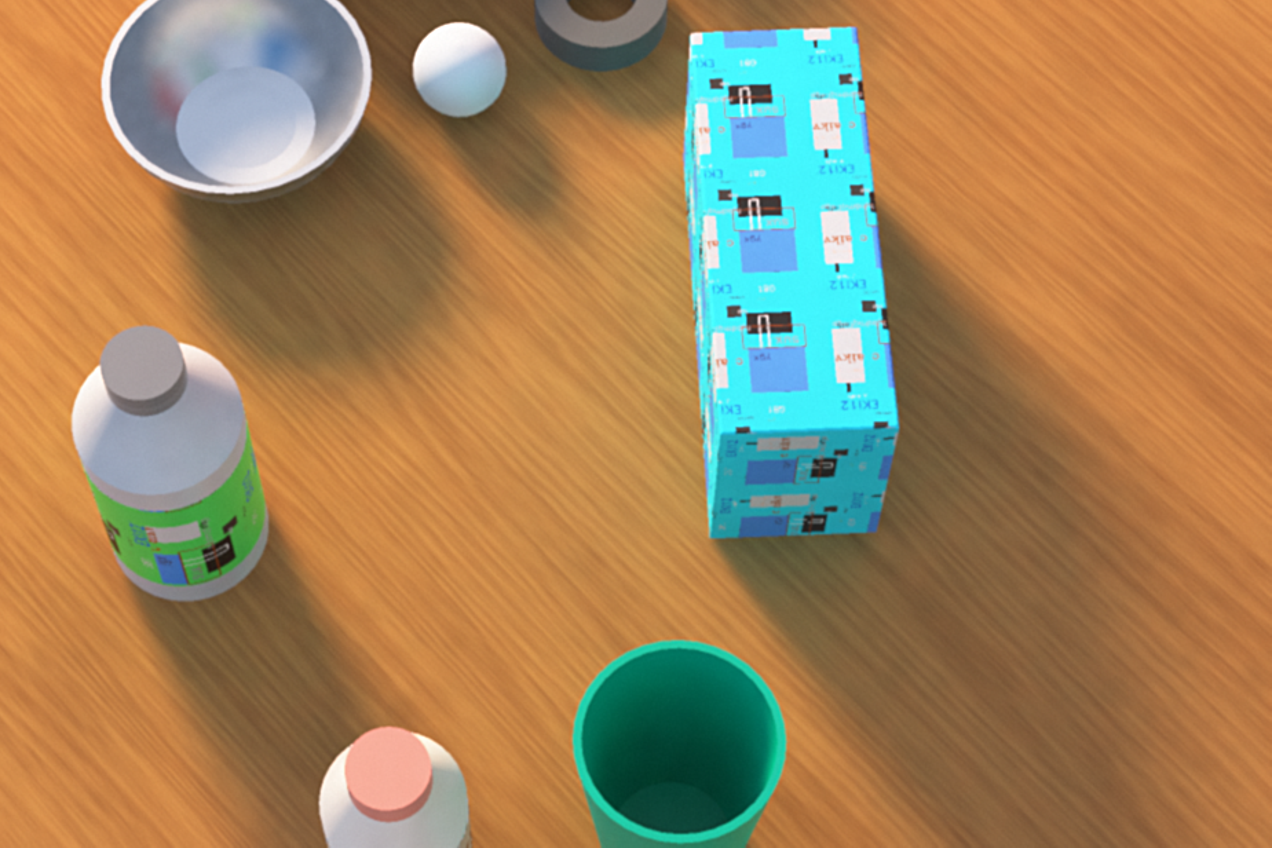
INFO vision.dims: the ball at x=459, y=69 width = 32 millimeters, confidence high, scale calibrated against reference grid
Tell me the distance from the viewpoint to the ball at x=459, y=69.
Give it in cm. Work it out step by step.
Real size = 3.2 cm (your figure)
Opposite edges: (427, 37), (492, 103)
Apparent size = √((492 − 427)² + (103 − 37)²) = 93 px
Focal length ≈ 2880 px
Distance = focal length × real size / apparent size = 2880 × 3.2 / 93 = 99.1 cm
